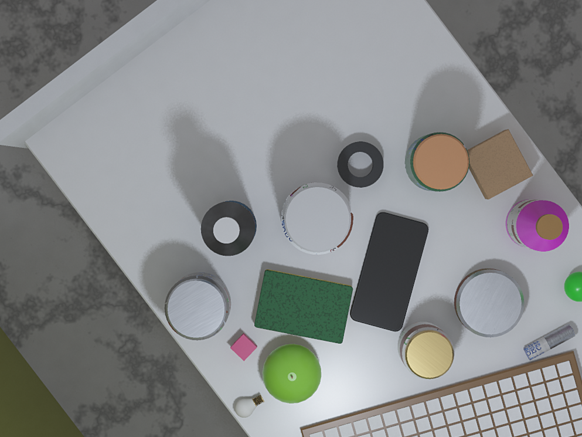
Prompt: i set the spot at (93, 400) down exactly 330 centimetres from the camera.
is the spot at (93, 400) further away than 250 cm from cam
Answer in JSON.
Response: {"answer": true}

